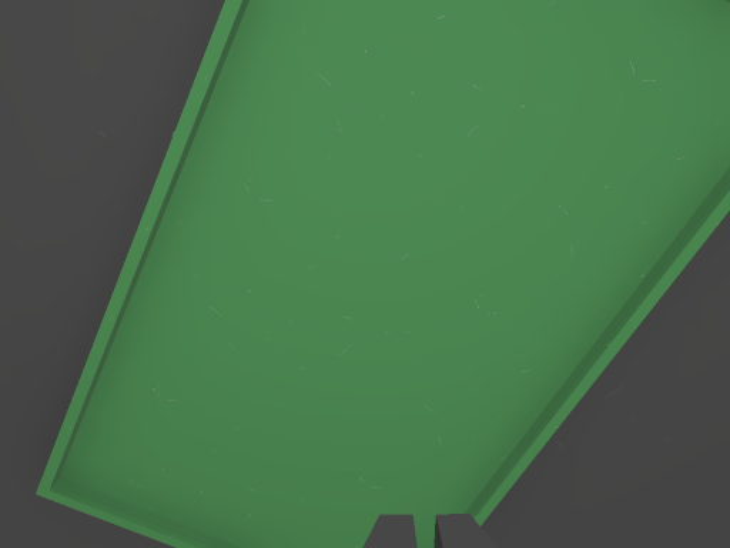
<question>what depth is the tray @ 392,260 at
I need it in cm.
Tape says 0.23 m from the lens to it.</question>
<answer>23 cm</answer>
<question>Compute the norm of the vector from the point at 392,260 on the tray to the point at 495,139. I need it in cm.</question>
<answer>about 6.3 cm</answer>
